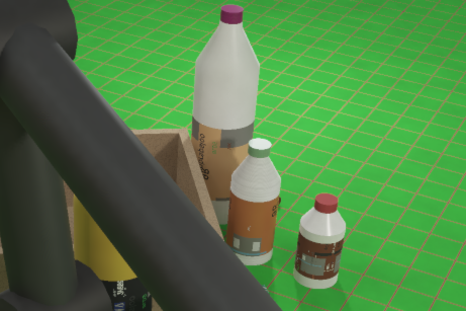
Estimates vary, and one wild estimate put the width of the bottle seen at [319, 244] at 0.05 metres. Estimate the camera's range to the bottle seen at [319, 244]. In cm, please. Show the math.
True size ≈ 5.6 cm
Endpoints: (298, 237), (341, 244)
Apparent size = √((341 − 298)² + (244 − 237)²) = 44 px
Focal length ≈ 1000 px
Depth = focal length × true size / apparent size = 1000 × 5.6 / 44 = 127.3 cm
